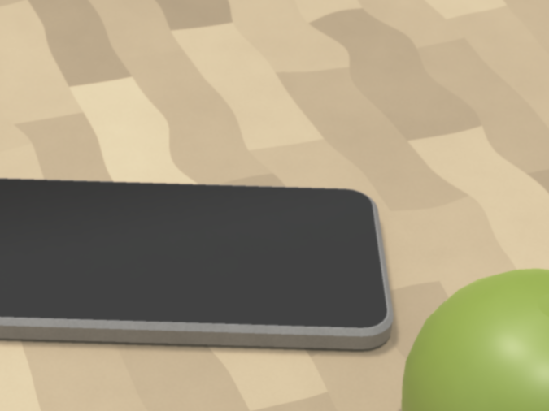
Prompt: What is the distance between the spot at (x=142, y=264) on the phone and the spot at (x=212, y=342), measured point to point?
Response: 3.6 centimeters

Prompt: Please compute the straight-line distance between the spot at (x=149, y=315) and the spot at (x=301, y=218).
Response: 6.8 centimeters

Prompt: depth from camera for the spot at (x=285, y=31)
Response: 58.5 centimeters

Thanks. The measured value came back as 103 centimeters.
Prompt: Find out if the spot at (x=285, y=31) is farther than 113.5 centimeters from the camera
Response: No

